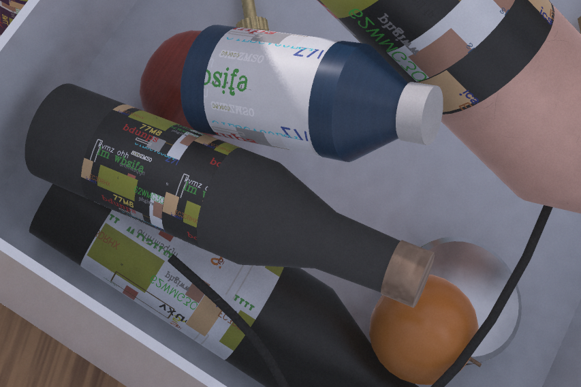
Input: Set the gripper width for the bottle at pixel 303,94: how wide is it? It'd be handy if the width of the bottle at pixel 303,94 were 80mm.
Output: 61mm.
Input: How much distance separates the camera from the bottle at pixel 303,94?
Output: 480mm.
